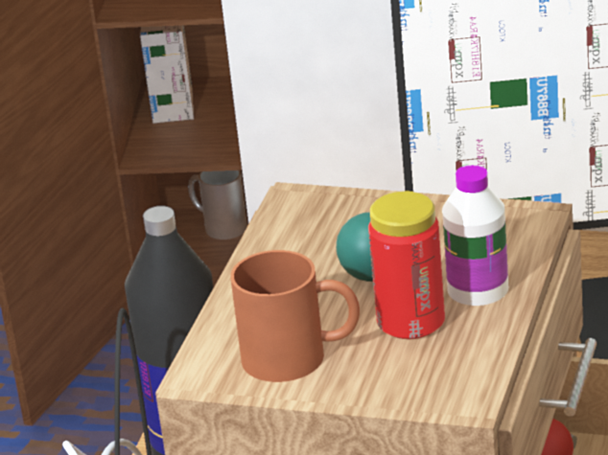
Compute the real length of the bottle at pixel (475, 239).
about 0.14 m
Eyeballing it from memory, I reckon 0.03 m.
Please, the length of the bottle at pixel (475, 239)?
about 0.14 m
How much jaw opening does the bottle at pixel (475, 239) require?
about 0.06 m
